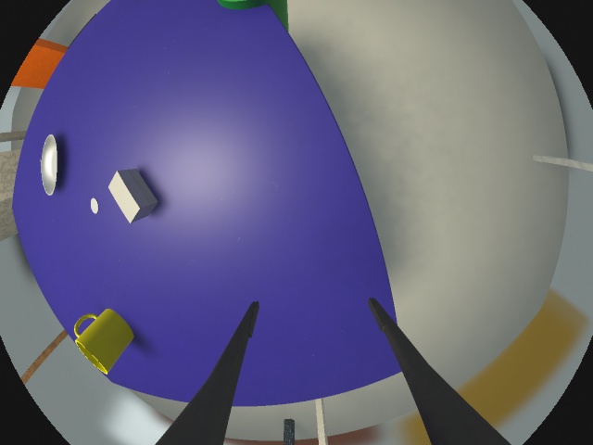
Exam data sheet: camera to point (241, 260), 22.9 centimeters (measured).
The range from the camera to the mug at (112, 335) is 22.7 centimeters.
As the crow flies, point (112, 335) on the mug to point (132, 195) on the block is 32.5 centimeters.
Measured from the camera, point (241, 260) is 22.9 centimeters away.
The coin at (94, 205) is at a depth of 20.3 centimeters.
